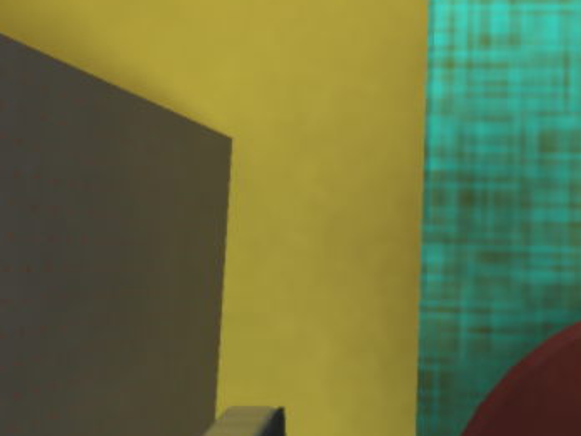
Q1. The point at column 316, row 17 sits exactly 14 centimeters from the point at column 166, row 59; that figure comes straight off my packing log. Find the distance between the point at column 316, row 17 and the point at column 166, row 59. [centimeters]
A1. 14

